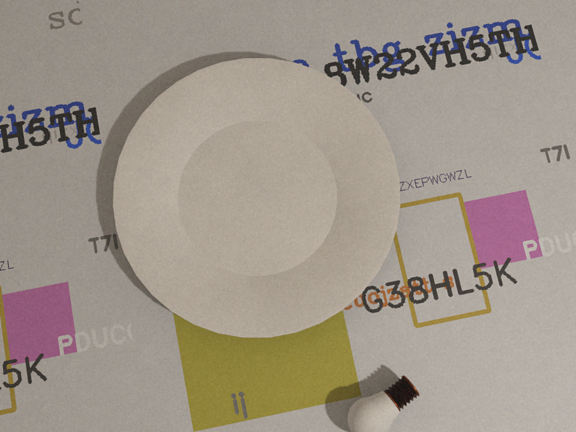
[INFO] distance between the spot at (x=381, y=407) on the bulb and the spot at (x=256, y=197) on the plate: 162 millimetres
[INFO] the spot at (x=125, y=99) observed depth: 519 millimetres
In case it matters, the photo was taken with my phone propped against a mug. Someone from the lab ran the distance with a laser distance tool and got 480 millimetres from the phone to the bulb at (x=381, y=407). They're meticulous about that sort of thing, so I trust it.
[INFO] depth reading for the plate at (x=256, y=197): 529 millimetres
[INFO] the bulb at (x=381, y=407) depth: 480 millimetres
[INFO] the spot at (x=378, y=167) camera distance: 523 millimetres
